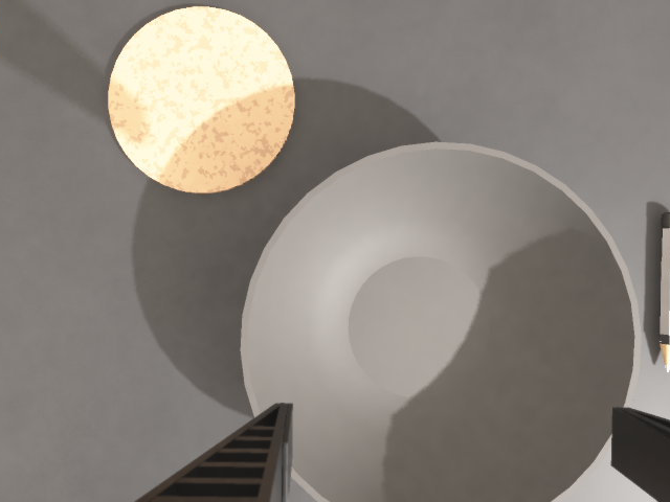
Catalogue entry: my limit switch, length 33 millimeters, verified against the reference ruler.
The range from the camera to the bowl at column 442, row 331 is 307 millimeters.
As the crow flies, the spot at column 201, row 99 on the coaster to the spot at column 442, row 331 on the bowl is 177 millimeters.
